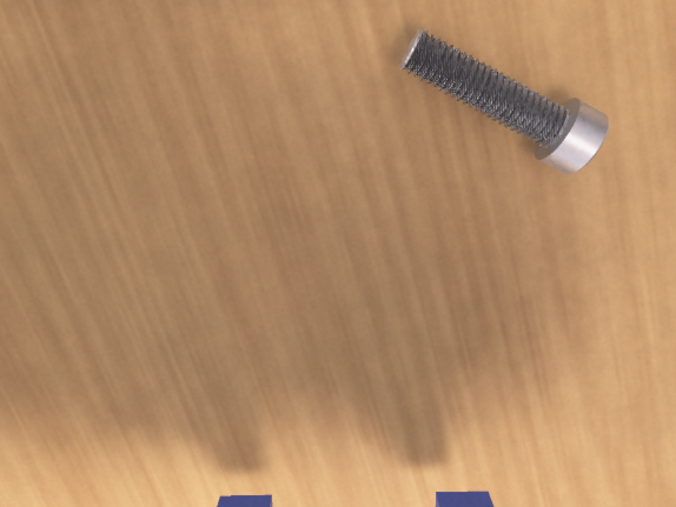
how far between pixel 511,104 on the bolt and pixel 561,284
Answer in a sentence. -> Pixel 511,104 on the bolt and pixel 561,284 are 4.1 cm apart.
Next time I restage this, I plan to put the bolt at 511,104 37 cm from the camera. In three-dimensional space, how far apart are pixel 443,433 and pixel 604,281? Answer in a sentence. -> Taking depth into account, pixel 443,433 and pixel 604,281 are 4.9 cm apart.
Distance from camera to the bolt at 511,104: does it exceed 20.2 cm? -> nope
